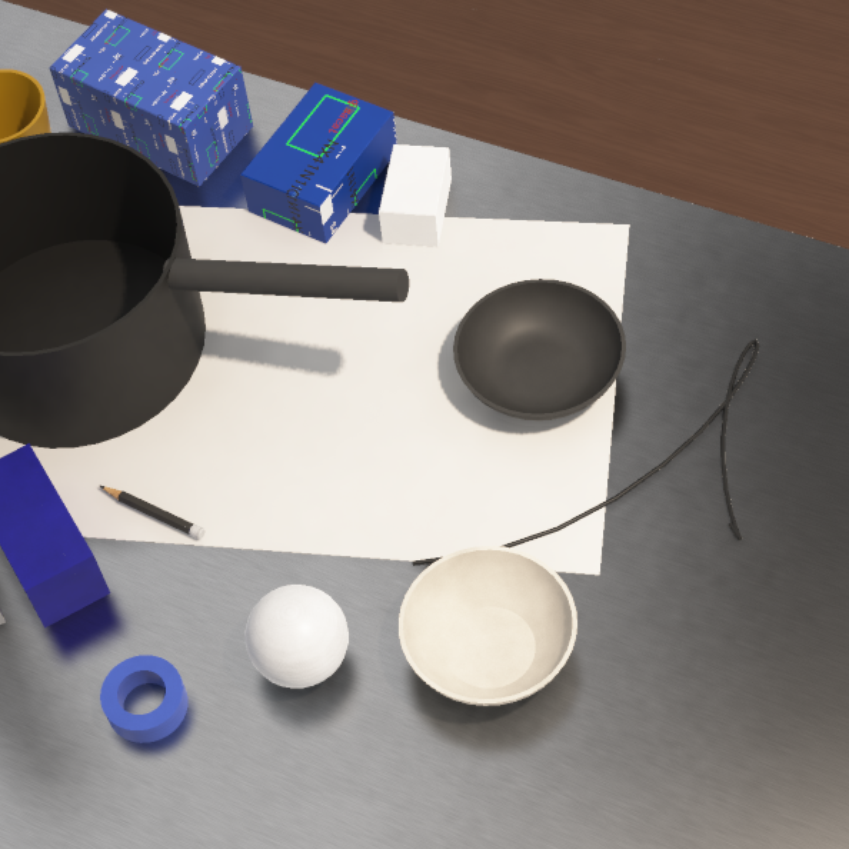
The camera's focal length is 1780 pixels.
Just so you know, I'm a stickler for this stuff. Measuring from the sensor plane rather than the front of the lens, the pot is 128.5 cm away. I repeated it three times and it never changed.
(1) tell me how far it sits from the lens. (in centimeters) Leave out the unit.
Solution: 128.5
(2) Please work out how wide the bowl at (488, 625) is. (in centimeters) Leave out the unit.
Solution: 10.7
